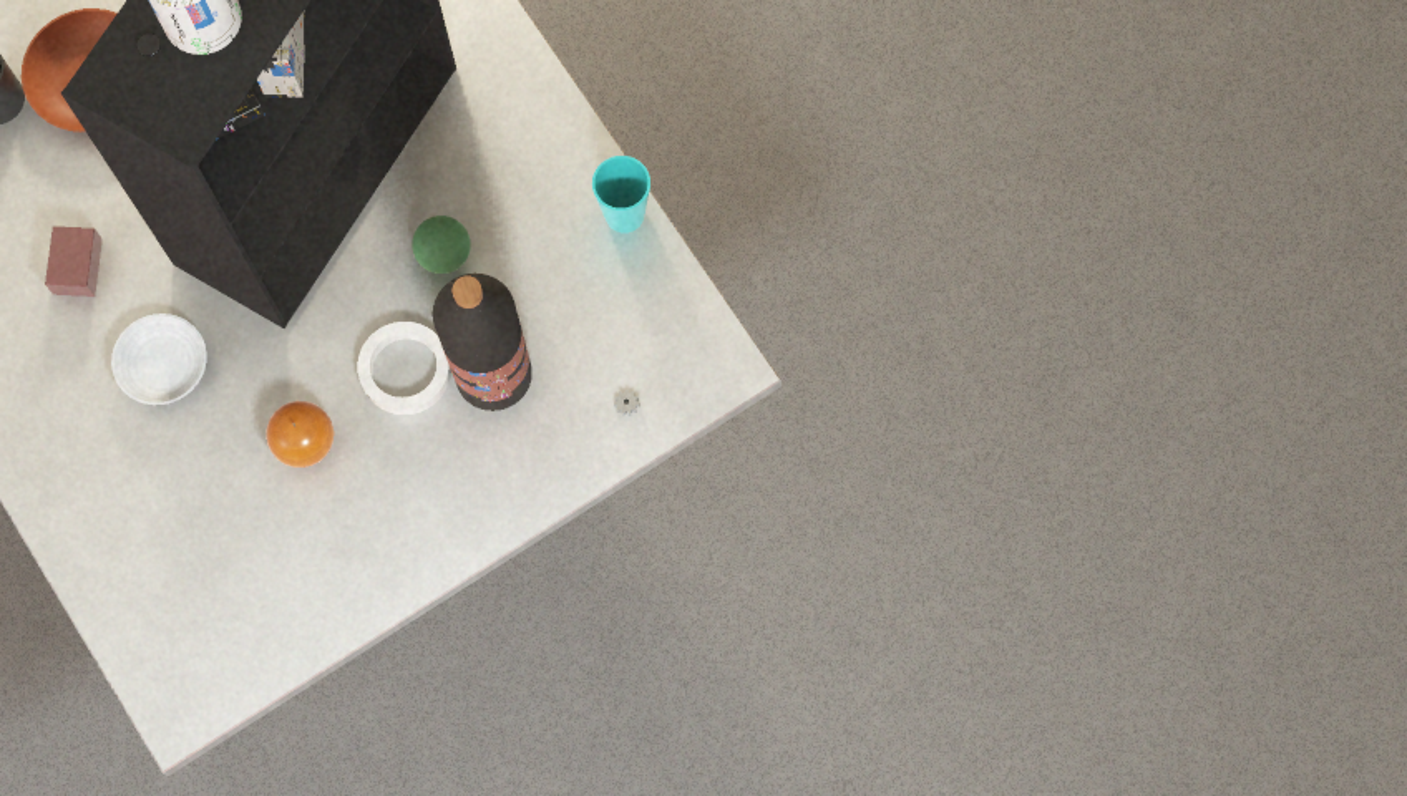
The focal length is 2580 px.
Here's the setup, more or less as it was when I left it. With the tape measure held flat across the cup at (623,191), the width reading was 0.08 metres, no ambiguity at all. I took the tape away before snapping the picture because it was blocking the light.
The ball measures 0.08 metres across.
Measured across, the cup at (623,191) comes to 0.08 metres.
